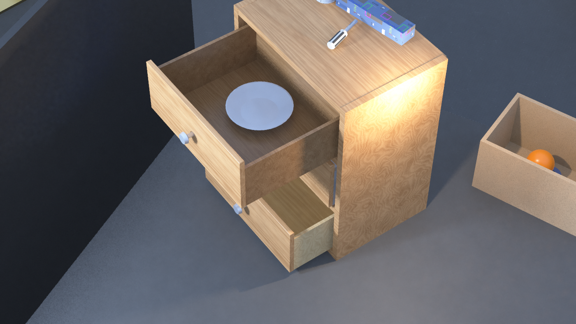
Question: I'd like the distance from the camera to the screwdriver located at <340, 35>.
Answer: roughly 2.57 m

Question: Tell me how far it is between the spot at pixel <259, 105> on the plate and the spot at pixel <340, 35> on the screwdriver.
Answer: roughly 0.26 m

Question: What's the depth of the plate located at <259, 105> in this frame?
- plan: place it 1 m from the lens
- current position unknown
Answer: roughly 2.67 m

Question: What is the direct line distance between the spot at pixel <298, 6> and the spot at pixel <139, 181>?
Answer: roughly 0.66 m

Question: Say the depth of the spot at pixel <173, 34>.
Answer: roughly 3.32 m

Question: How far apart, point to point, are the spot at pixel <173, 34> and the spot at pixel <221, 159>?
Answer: roughly 0.96 m

